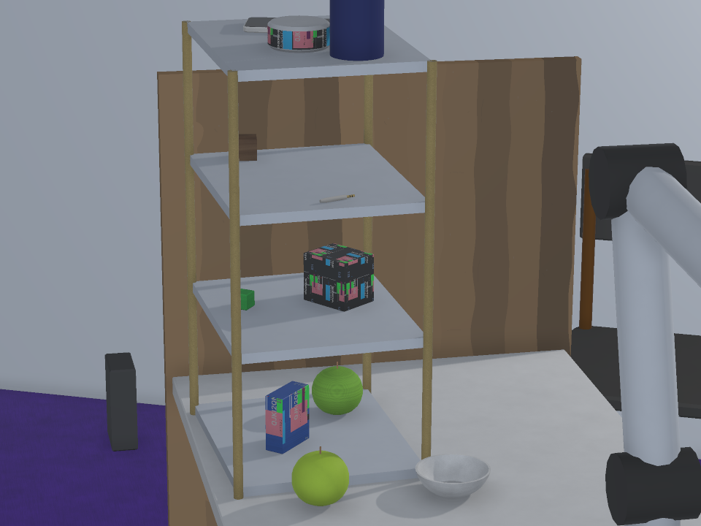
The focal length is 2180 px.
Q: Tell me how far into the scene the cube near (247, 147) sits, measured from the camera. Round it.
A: 3.1 m
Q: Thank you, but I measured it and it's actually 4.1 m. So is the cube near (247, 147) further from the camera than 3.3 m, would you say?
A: yes
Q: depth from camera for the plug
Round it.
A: 3.9 m
